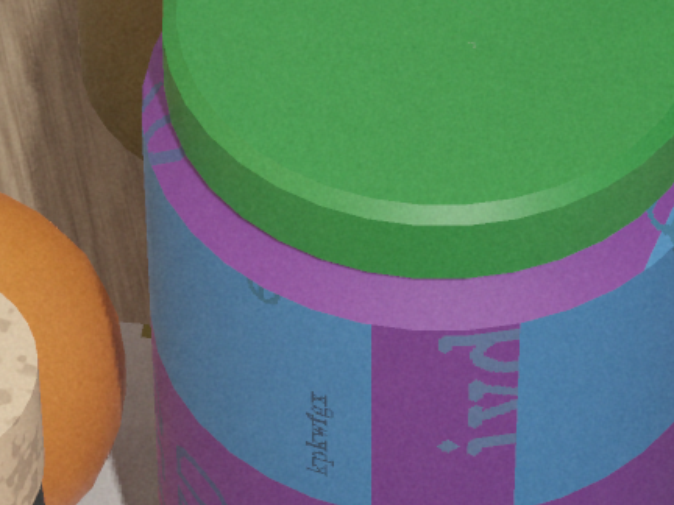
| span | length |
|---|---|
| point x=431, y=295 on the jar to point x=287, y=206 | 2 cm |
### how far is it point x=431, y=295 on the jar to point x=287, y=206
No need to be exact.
2 cm.

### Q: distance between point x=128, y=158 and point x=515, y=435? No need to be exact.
15 cm.

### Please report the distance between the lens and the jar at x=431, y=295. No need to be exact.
63 cm.

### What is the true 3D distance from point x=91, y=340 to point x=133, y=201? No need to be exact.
7 cm.

